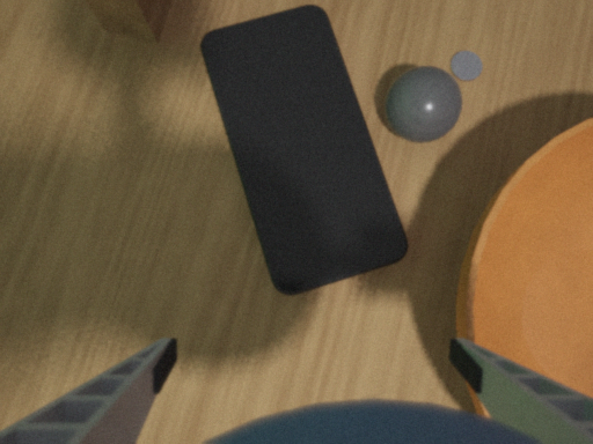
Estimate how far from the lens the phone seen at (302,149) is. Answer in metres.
0.25 m or so.
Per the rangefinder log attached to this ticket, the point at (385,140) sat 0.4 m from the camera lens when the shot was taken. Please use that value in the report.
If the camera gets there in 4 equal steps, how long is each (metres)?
It works out to 0.1 m.
